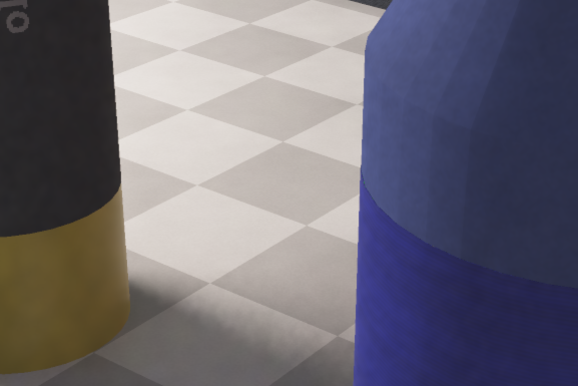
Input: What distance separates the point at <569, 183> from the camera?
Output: 14.9 cm.
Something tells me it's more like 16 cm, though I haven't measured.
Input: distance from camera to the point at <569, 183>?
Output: 14.9 cm.
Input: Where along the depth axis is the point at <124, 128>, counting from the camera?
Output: 47.1 cm.
